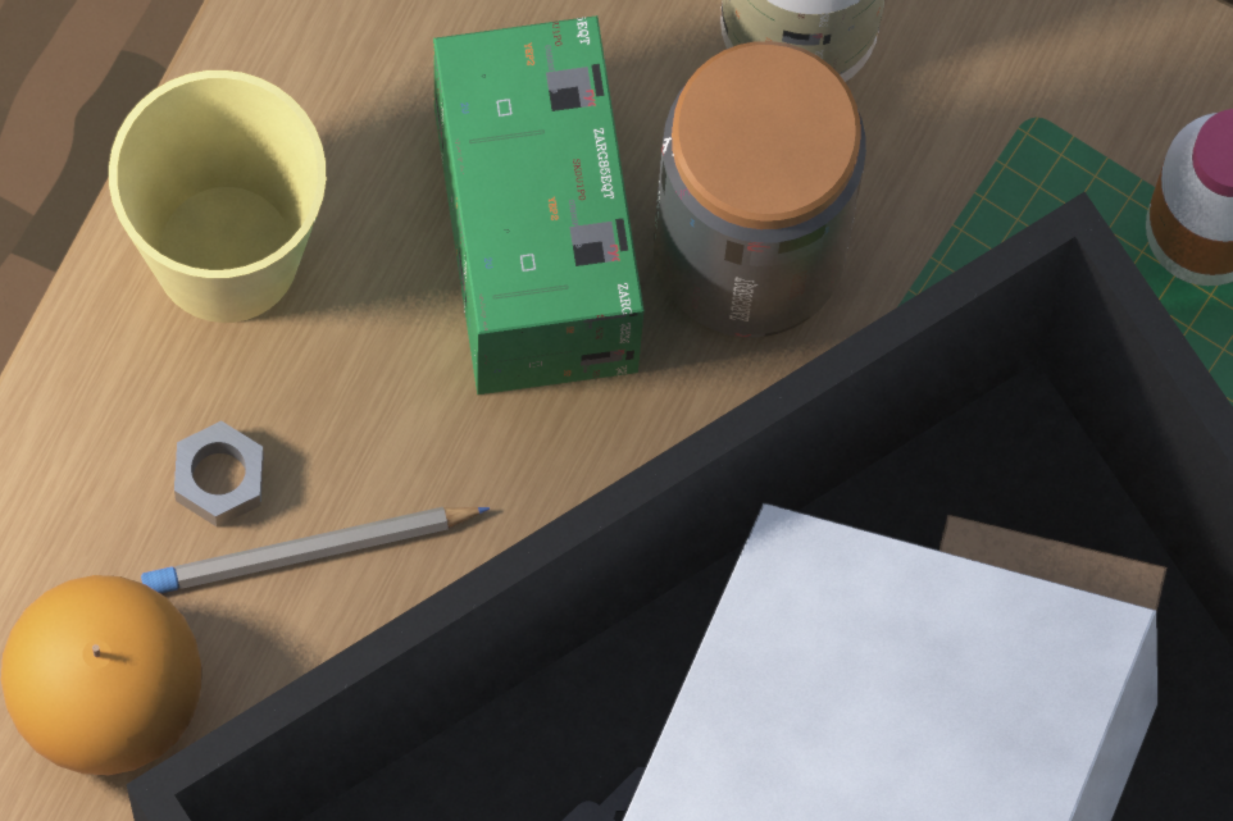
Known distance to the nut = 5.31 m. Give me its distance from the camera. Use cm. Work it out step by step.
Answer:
Depth: about 531.0 cm (as stated)
Answer: 531.0 cm
